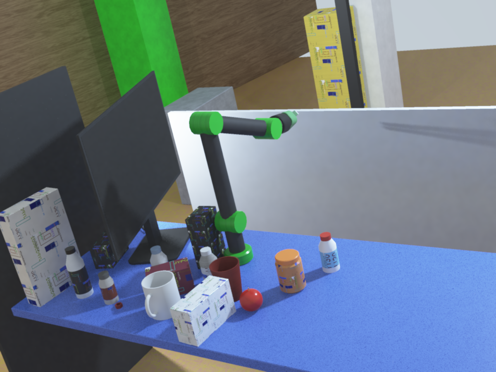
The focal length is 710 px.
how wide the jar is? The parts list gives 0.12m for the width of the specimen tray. 0.07m.
